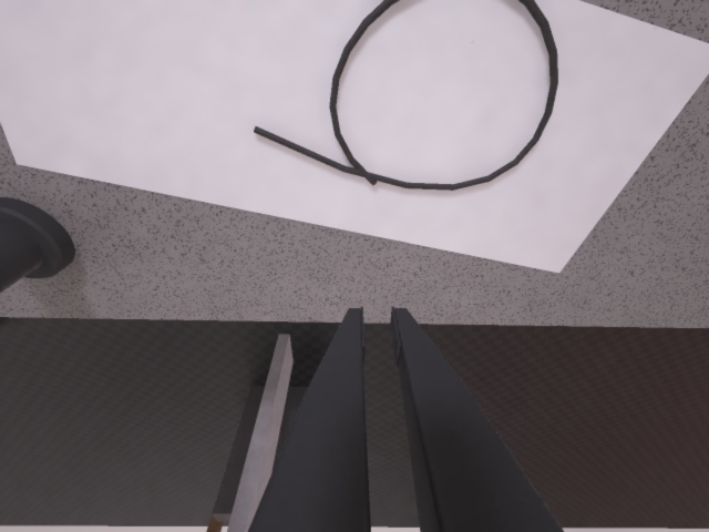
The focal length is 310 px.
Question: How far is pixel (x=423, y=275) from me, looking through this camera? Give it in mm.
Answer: Roughly 369 mm.

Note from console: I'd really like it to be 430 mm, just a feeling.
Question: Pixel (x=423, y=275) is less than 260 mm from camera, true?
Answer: No.

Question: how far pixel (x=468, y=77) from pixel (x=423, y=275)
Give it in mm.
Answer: Roughly 203 mm.

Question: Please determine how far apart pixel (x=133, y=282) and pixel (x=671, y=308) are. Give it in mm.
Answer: Roughly 684 mm.

